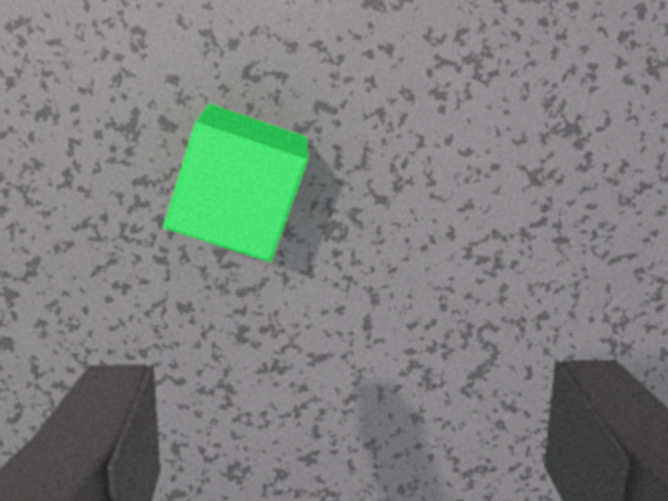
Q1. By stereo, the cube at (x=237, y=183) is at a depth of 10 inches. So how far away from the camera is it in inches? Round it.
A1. 10

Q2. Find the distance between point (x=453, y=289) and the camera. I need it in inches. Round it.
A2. 13

